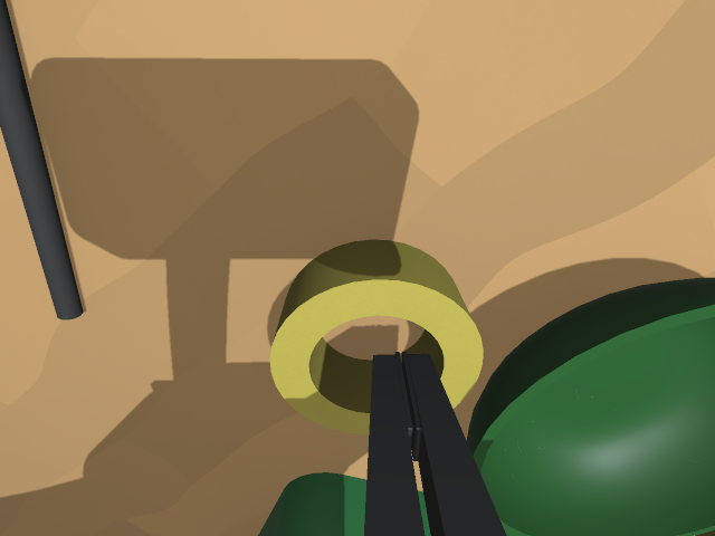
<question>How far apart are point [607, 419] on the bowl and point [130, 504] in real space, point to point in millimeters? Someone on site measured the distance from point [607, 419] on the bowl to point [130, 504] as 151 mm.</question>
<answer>The answer is 151 mm.</answer>
